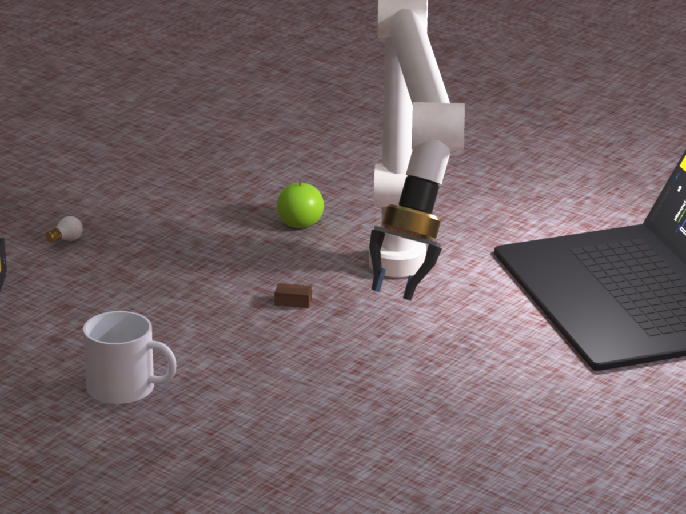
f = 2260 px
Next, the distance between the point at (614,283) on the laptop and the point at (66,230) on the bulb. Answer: 0.78 m
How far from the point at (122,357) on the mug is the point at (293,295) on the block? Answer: 0.33 m
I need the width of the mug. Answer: 0.11 m
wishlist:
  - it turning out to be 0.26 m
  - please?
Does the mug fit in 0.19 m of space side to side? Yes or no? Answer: yes
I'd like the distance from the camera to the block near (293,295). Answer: 3.08 m
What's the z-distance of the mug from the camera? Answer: 2.83 m
